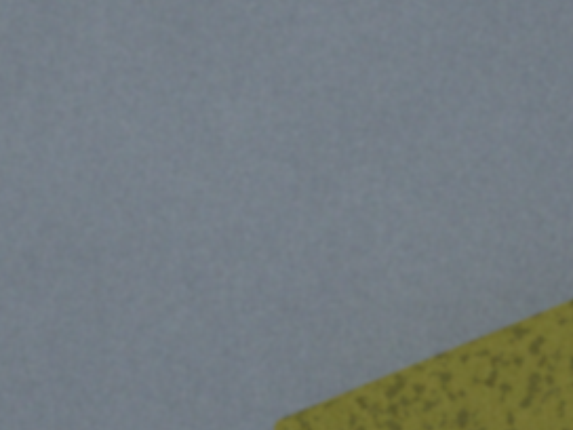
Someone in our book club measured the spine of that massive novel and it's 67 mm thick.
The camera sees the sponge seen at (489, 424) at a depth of 213 mm.
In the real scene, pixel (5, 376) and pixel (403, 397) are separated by 171 mm, point to point.
